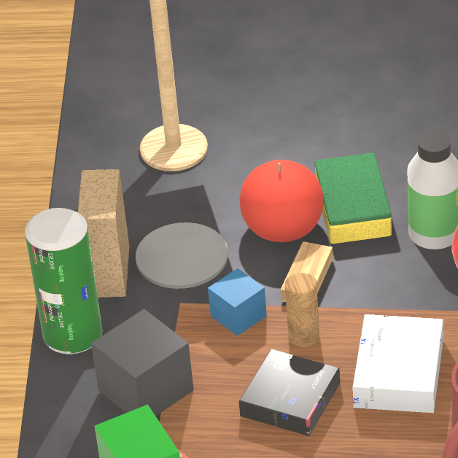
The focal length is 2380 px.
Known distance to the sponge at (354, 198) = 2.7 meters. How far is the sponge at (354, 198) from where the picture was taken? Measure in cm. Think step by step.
Depth = 270.0 cm (as stated)
Answer: 270.0 cm
